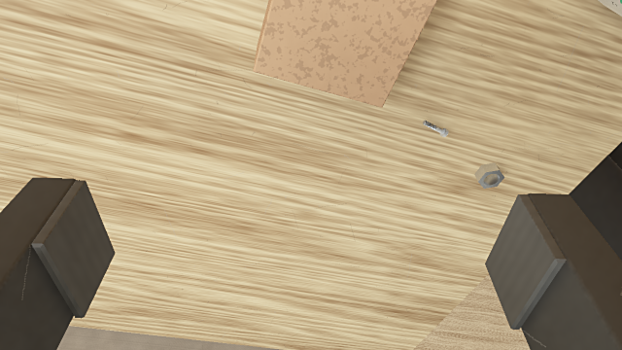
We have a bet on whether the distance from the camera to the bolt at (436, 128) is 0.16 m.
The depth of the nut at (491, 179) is 0.3 m.
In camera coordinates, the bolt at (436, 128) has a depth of 0.27 m.
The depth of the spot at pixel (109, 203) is 0.31 m.
